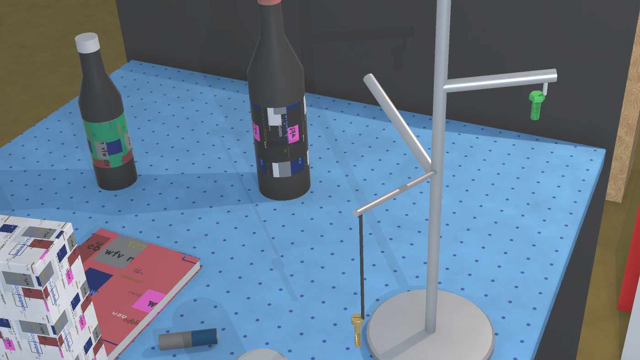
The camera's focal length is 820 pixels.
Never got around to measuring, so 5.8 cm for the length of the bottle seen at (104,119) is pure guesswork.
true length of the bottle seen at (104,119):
23.6 cm
